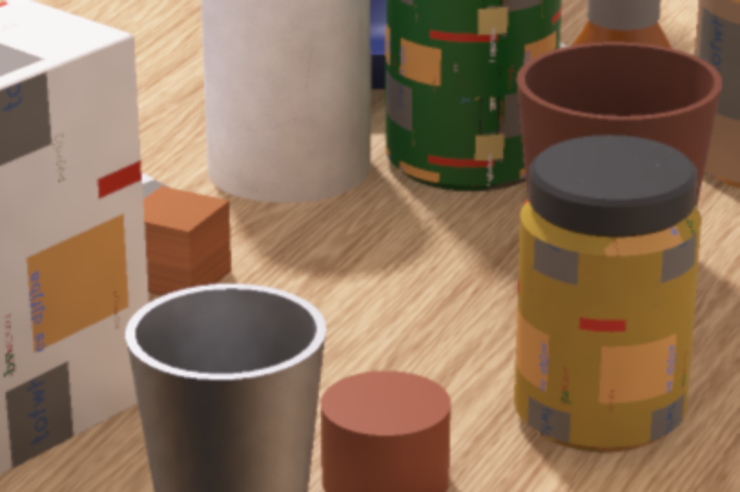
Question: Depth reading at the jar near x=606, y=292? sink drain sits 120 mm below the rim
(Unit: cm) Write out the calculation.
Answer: Real size ≈ 6.5 cm
Edges: (517, 290), (696, 296)
Size in the image = √((696 - 517)² + (296 - 290)²) = 179 px
Focal length ≈ 2390 px
Depth = focal length · real size / size in the image = 2390 · 6.5 / 179 = 86.8 cm
